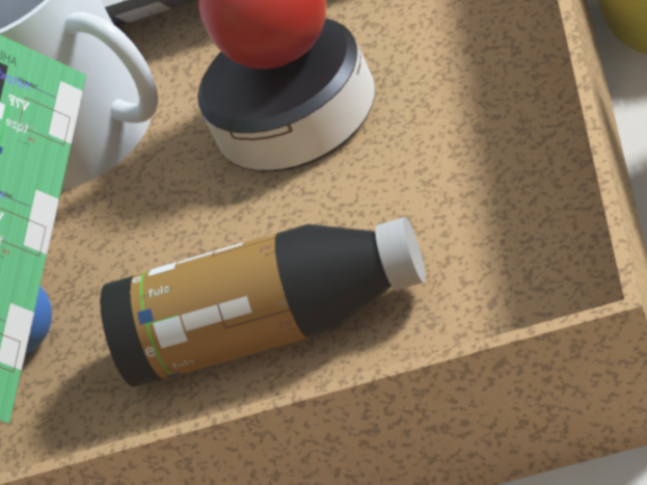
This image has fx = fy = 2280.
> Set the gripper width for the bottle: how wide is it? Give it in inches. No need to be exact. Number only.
2
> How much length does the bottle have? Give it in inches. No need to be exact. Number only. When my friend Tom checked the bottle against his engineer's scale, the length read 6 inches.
6
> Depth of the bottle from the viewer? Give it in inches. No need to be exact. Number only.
41
